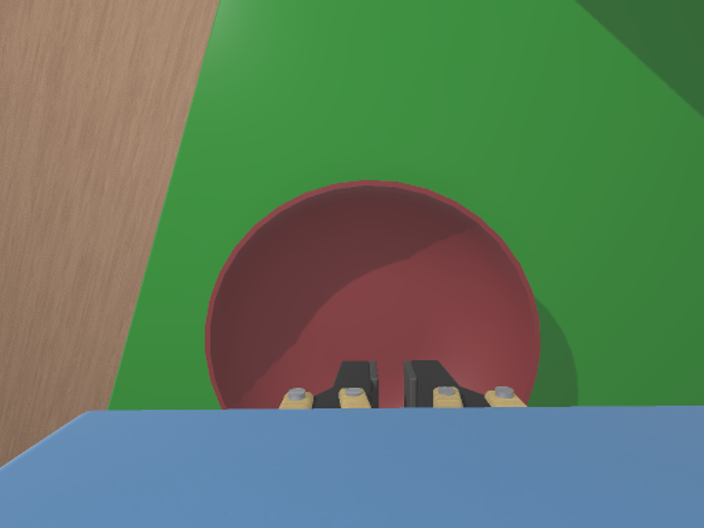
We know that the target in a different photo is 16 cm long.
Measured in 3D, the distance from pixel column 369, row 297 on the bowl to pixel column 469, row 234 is 7.9 cm.
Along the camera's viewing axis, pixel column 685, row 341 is 25.6 cm out.
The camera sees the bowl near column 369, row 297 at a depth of 25.6 cm.
